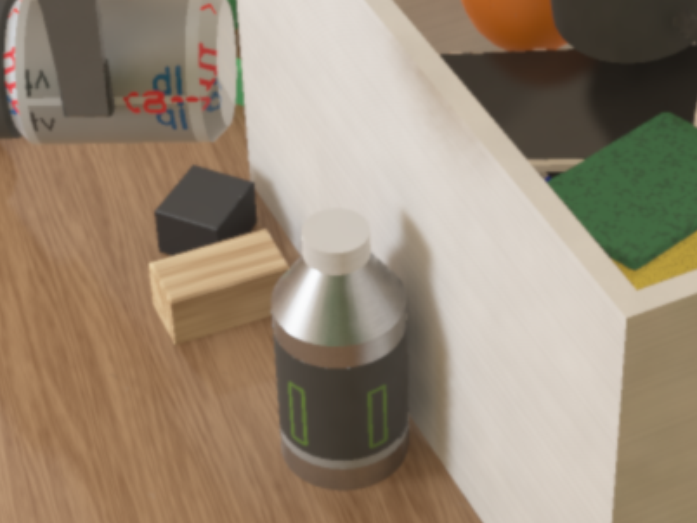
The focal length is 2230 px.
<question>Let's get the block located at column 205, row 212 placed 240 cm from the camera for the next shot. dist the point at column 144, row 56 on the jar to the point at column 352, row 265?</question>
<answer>~18 cm</answer>
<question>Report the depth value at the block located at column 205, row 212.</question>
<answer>~114.8 cm</answer>
